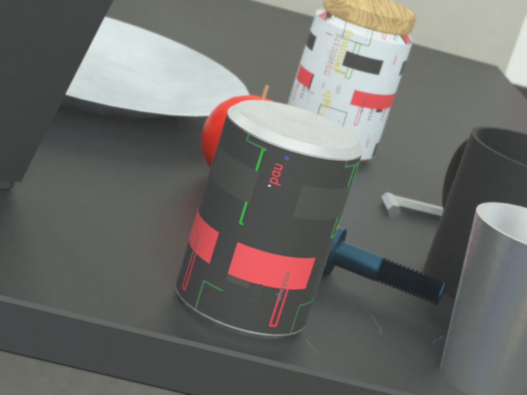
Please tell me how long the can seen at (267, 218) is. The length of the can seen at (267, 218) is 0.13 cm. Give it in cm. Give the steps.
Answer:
0.13 cm can't be right, so I'll go by the picture.
Depth ≈ 81.9 cm
Edge pixels: (230, 331), (302, 109)
Apparent size = √((302 - 230)² + (331 - 109)²) = 233 px
Focal length ≈ 1540 px
Physical size = depth · apparent size / focal length = 81.9 · 233 / 1540 = 12.4 cm
